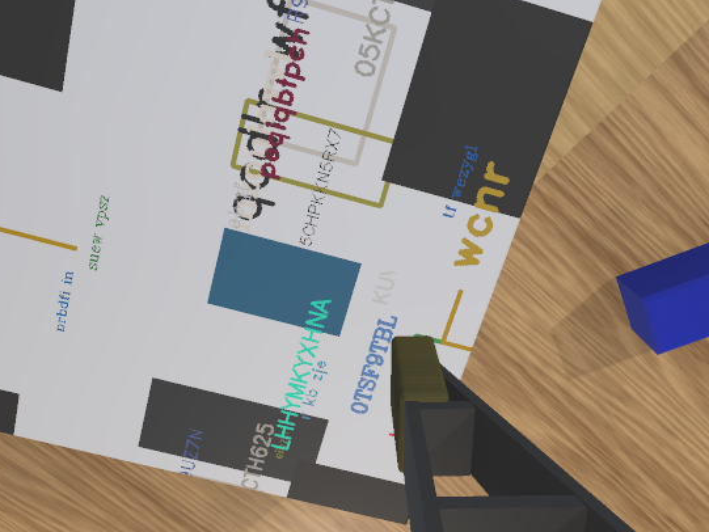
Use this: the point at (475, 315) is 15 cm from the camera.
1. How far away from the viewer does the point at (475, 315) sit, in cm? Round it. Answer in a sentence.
It's 15 cm away.
